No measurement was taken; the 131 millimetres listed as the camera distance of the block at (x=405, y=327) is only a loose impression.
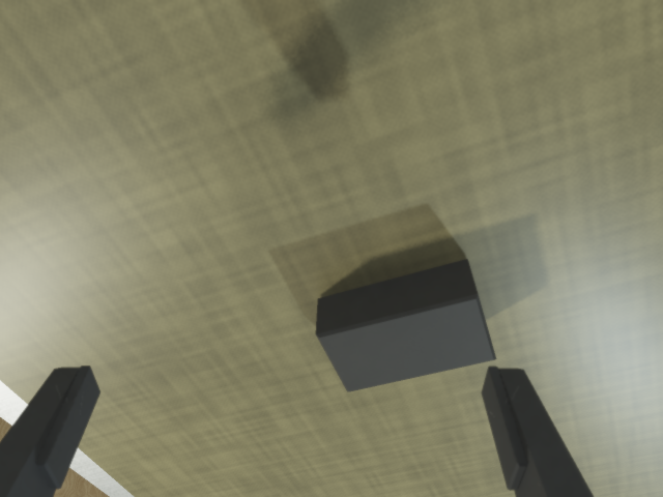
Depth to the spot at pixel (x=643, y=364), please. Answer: I'd estimate 204 millimetres.
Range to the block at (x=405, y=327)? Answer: Close to 168 millimetres.
